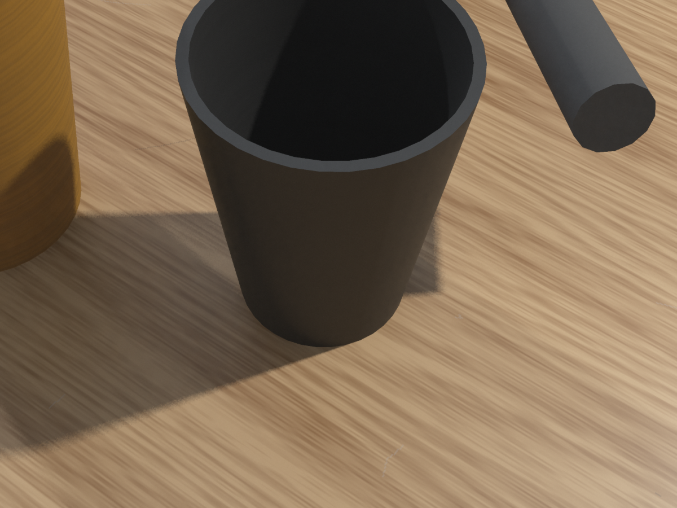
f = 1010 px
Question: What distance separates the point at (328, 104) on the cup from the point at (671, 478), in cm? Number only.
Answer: 13.9

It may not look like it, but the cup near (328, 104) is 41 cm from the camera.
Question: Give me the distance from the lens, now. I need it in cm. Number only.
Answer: 41

